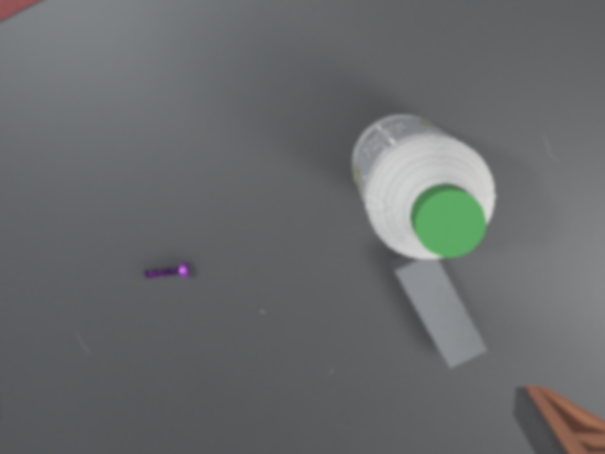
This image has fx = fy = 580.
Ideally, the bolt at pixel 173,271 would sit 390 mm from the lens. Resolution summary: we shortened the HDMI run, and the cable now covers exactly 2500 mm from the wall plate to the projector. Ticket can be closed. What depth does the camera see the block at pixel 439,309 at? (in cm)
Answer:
38.8 cm
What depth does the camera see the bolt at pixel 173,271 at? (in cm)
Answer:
39.2 cm
